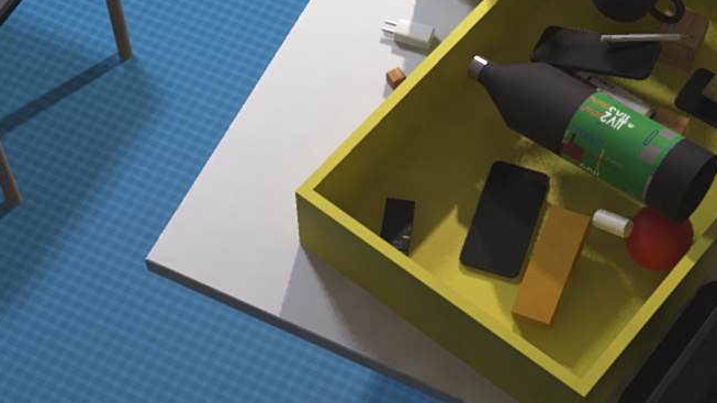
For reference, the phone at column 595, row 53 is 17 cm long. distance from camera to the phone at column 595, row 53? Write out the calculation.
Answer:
Actual size ≈ 17.0 cm (as stated)
Opposite edges: (536, 43), (656, 62)
Size in pixels = √((656 − 536)² + (62 − 43)²) = 121 px
Focal length ≈ 1560 px
Depth = focal length × actual size / size in pixels = 1560 × 17.0 / 121 = 219.2 cm
